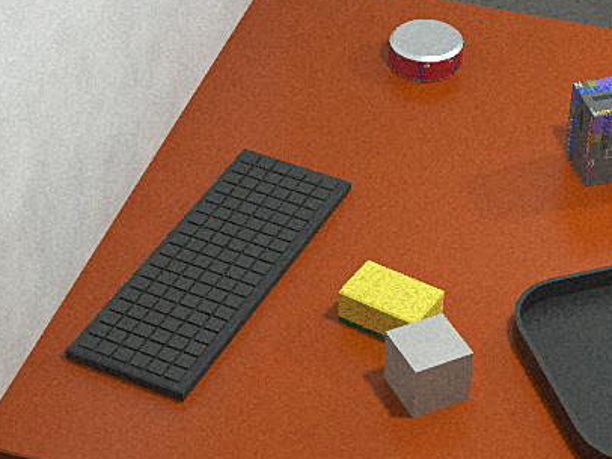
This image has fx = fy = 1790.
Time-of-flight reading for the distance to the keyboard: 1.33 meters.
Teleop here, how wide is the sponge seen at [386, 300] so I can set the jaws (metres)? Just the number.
0.06
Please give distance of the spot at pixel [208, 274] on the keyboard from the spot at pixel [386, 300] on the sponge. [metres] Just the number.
0.14
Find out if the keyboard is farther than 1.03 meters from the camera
Yes
